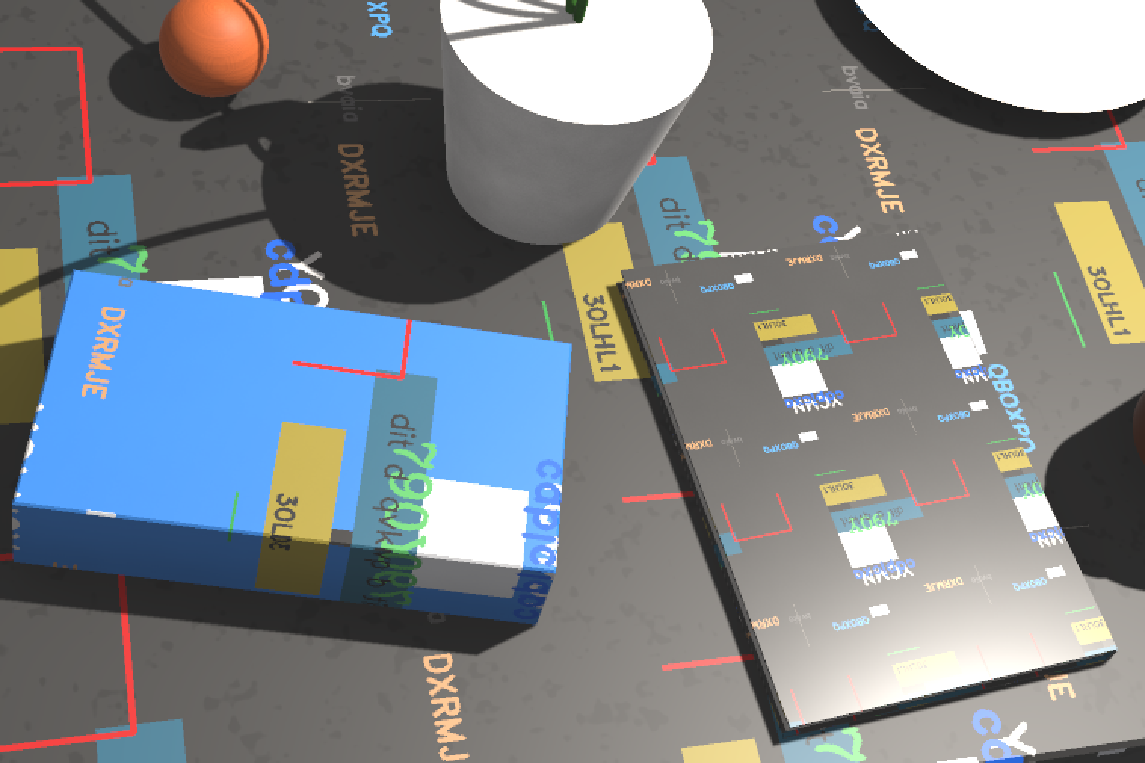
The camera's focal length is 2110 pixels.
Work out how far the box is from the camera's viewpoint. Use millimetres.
719

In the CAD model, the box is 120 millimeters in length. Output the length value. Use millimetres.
120

